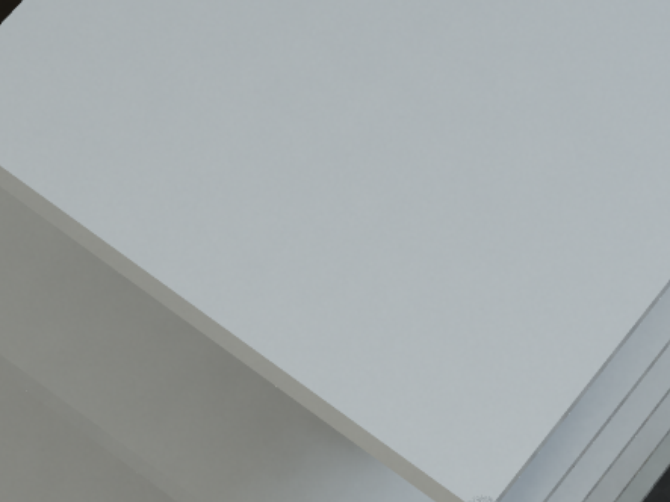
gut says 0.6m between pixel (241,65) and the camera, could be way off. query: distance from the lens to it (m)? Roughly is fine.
1.3
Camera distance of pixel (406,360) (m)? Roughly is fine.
1.3
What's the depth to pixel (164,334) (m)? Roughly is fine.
1.4
